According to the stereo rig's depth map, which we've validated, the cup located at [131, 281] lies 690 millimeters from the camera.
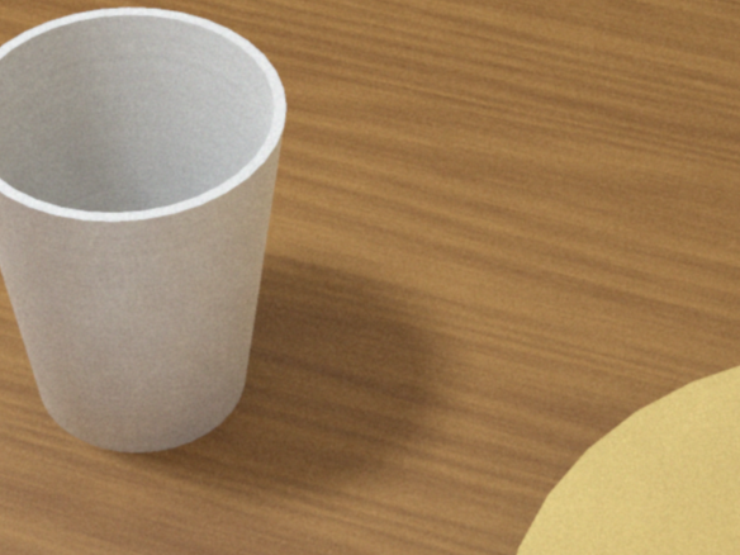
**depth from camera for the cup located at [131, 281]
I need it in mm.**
690

